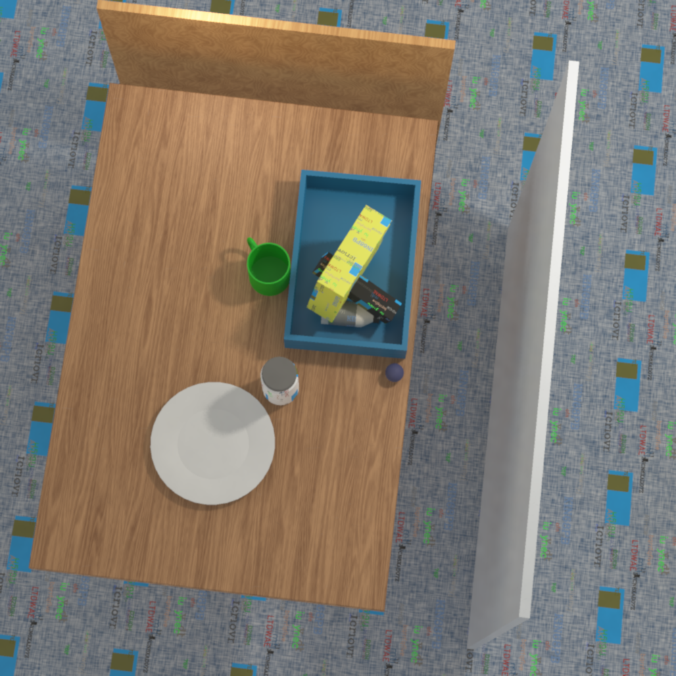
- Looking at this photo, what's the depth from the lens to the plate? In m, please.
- Approximately 3.33 metres.
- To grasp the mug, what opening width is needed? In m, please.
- Probably around 0.09 metres.
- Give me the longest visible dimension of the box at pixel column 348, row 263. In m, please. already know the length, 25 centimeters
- It's 0.25 metres, as stated.
